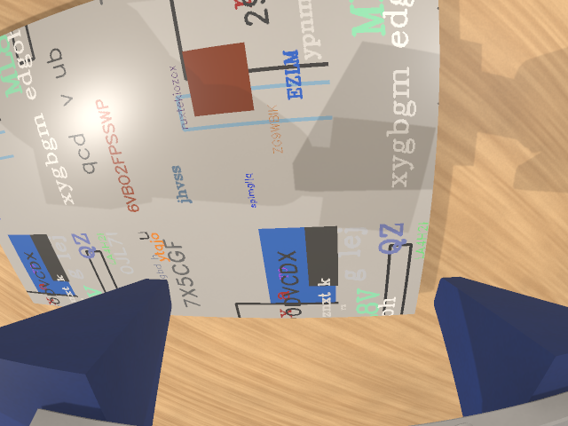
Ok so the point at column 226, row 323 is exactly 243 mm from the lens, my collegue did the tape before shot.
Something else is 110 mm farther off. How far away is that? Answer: 353 mm
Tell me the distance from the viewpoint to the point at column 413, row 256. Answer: 180 mm
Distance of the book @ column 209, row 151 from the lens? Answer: 159 mm
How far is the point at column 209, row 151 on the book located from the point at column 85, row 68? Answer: 67 mm
